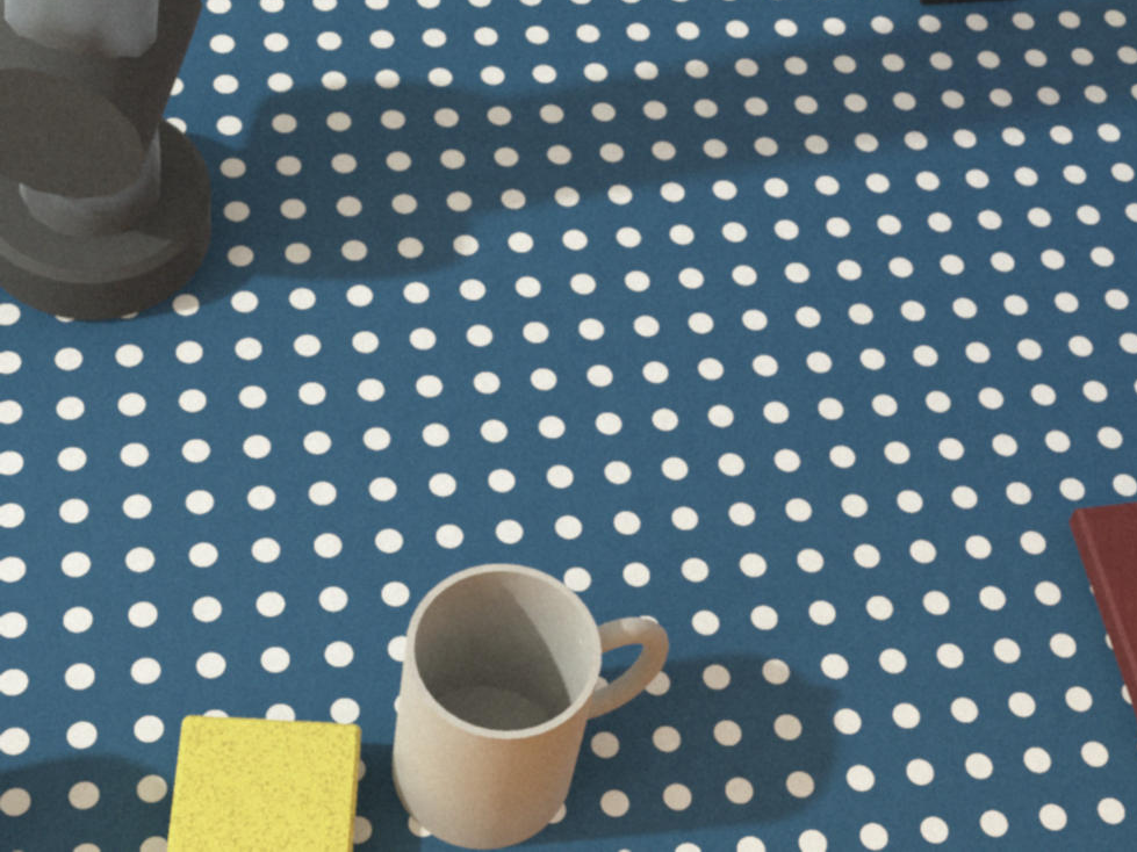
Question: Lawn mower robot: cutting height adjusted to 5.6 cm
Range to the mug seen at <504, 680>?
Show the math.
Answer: Actual size ≈ 8.1 cm
Edges: (408, 629), (578, 753)
Size in the image = √((578 - 408)² + (753 - 629)²) = 210 px
Focal length ≈ 2390 px
Depth = focal length × actual size / size in the image = 2390 × 8.1 / 210 = 92.2 cm
